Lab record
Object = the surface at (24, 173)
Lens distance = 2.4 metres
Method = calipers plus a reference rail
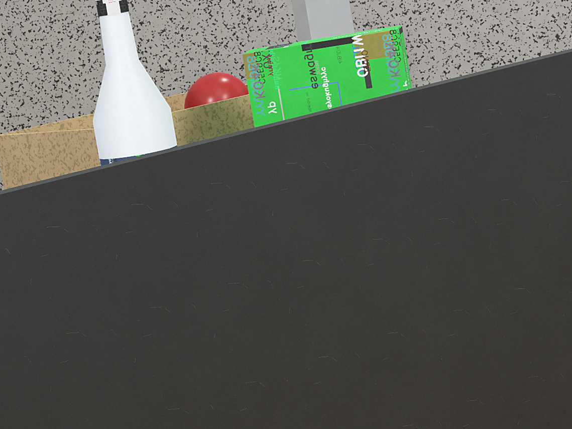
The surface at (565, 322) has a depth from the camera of 1.8 metres.
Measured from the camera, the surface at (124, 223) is 1.5 metres away.
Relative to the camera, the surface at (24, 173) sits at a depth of 2.4 metres.
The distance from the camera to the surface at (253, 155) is 1.6 metres.
